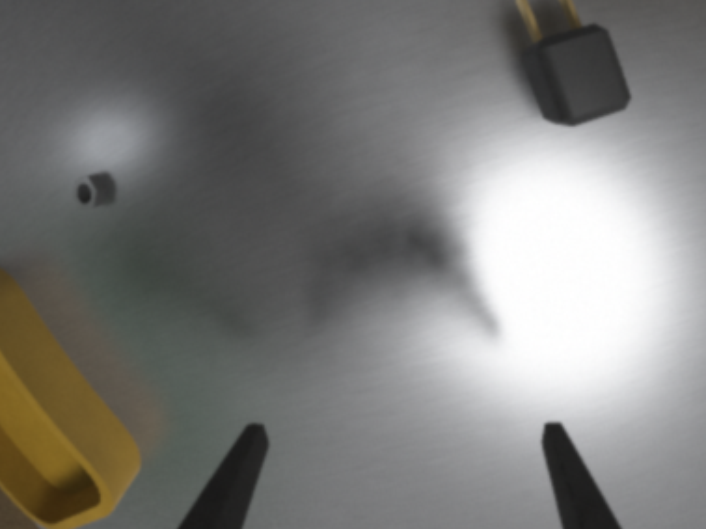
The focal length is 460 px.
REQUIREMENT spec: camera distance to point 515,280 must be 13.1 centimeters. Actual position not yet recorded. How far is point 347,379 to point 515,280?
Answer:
7.5 centimeters
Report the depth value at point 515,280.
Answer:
15.1 centimeters
